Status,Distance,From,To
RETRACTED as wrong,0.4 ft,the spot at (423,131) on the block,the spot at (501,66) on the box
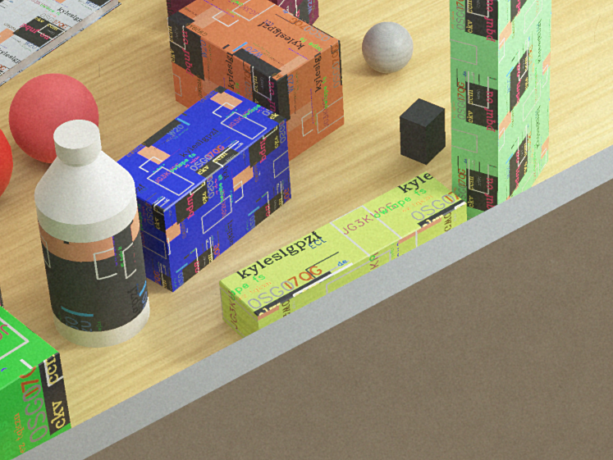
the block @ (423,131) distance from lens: 6 ft
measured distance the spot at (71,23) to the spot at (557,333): 2.6 ft
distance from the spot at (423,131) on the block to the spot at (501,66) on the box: 0.5 ft
